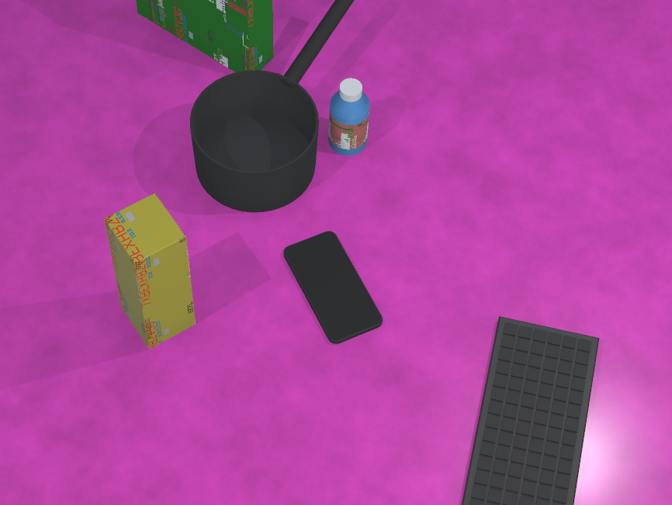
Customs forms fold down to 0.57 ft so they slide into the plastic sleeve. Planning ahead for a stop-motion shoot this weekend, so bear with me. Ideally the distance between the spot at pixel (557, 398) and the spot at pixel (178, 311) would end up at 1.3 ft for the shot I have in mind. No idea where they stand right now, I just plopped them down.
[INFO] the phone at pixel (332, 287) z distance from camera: 6 ft
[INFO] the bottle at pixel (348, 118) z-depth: 6.2 ft
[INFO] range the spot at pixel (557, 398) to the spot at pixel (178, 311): 1.6 ft
